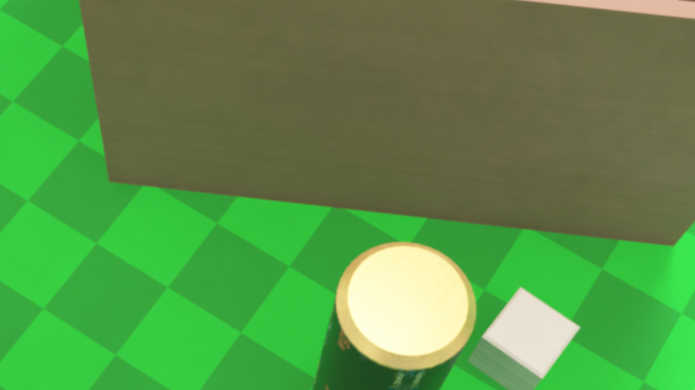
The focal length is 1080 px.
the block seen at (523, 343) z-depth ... 507 millimetres
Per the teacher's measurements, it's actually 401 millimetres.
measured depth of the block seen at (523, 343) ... 401 millimetres
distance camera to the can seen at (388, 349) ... 313 millimetres
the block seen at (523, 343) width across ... 27 millimetres
